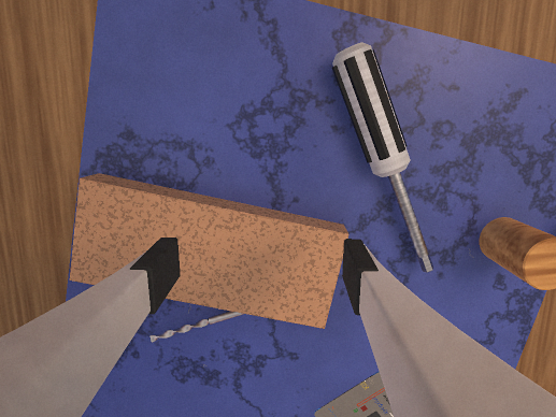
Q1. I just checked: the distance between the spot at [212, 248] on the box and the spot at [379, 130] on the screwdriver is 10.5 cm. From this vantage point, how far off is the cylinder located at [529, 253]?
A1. 17.1 cm

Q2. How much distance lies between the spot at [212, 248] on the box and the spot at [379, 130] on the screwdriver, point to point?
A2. 10.5 cm

